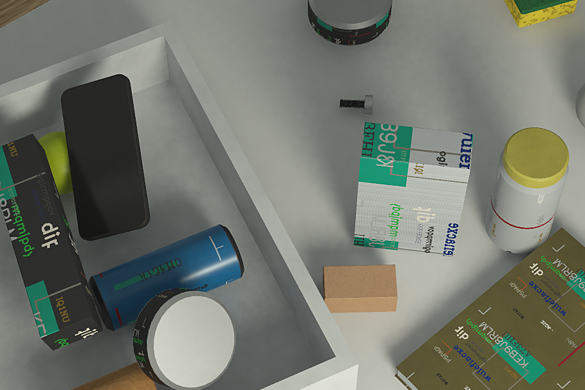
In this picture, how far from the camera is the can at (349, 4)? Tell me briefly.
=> It's about 1.46 m away.
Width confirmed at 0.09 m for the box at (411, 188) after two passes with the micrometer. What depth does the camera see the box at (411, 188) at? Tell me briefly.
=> It's 1.23 m away.
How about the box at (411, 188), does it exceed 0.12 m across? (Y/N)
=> N
